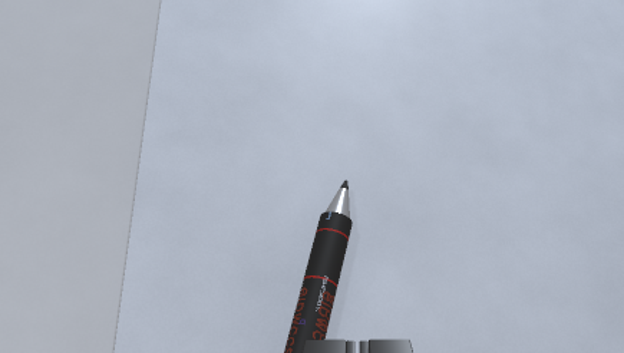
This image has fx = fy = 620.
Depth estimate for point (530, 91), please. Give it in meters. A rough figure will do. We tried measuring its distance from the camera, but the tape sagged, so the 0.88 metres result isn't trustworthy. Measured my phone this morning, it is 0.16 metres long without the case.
0.29
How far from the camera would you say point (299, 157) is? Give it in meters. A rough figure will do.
0.25
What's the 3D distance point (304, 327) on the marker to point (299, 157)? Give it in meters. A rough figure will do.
0.08
